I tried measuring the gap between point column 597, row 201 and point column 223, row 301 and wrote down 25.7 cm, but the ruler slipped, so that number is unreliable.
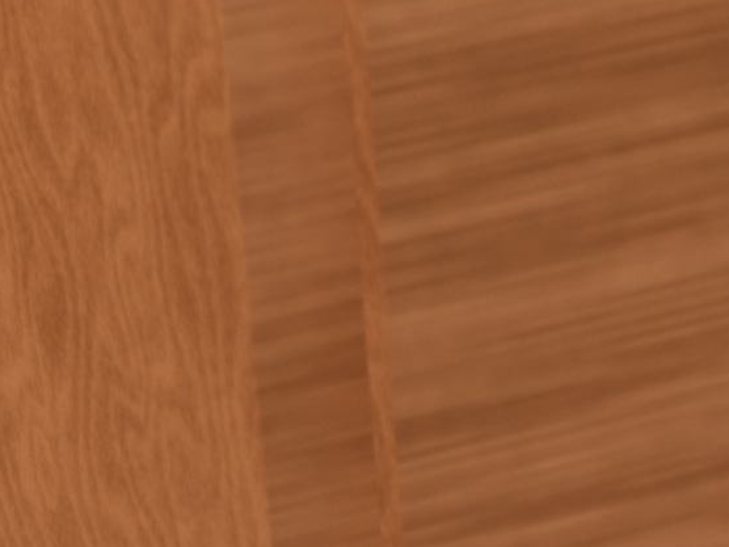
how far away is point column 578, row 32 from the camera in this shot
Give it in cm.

approx. 15.9cm

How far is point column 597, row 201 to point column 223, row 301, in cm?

approx. 2cm

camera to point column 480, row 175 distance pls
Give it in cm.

approx. 16cm

